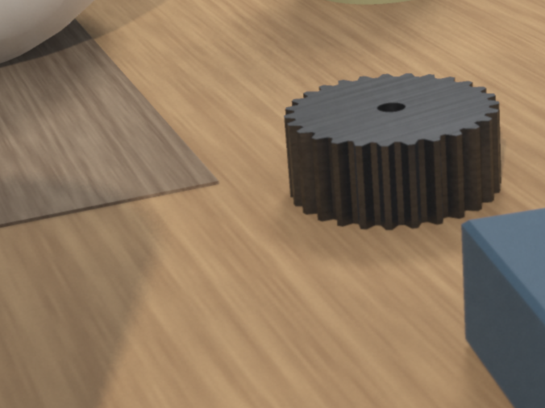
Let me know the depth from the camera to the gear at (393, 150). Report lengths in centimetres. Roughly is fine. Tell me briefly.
Roughly 33 cm from the viewpoint.

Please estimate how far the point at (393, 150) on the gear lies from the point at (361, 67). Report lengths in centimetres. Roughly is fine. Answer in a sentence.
I get 12 cm.

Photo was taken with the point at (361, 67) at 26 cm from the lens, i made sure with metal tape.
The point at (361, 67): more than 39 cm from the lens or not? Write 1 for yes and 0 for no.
0

